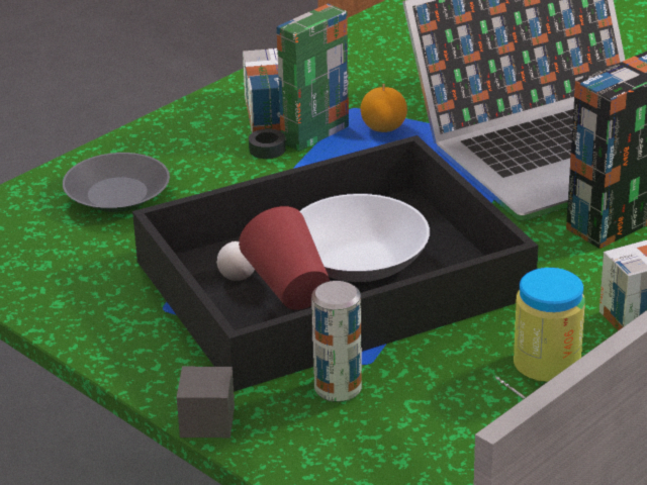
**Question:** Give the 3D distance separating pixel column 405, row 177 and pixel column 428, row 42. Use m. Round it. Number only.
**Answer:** 0.2

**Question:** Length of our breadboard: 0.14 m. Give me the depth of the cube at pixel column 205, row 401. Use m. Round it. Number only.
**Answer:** 1.9

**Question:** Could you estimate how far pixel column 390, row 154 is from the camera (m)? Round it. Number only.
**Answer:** 2.3

